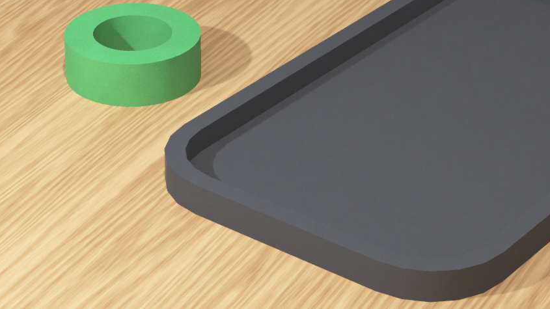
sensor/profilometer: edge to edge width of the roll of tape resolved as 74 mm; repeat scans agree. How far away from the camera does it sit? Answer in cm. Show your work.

Real span ≈ 7.4 cm (your figure)
Endpoints: (65, 54), (200, 54)
Span in pixels = 200 − 65 = 135 px
Focal length ≈ 1980 px
Distance = focal length × real span ÷ span in pixels = 1980 × 7.4 ÷ 135 = 108.5 cm
